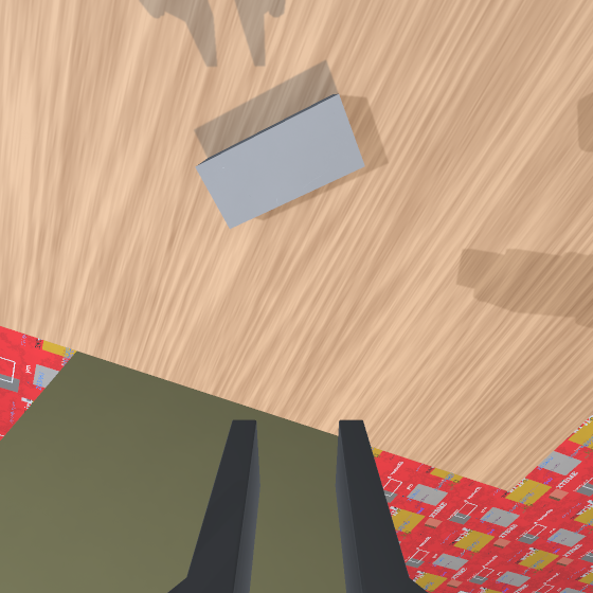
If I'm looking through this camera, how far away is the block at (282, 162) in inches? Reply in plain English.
That's 9.5 in.
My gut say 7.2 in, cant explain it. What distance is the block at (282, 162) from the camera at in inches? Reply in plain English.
Roughly 9.5 in.
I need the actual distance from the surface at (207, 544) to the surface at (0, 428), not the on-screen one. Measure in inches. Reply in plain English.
Straight line: 65.8 in.
